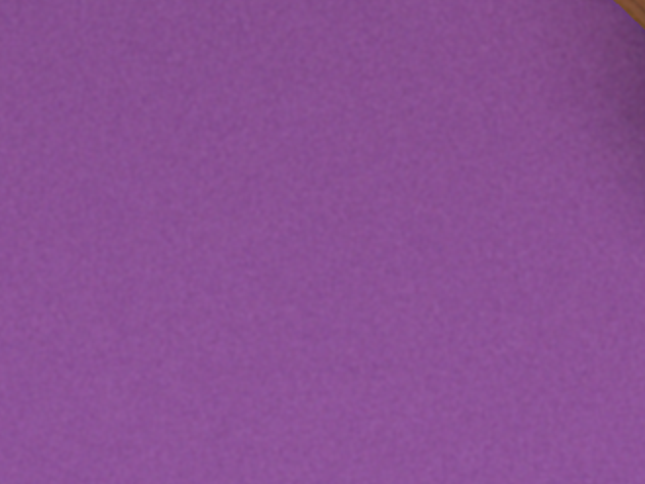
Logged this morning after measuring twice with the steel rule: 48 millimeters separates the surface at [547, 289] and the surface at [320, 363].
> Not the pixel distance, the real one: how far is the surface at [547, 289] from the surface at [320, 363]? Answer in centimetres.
4.8 centimetres.
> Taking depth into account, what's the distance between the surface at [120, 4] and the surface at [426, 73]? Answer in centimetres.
Approx. 6.6 centimetres.
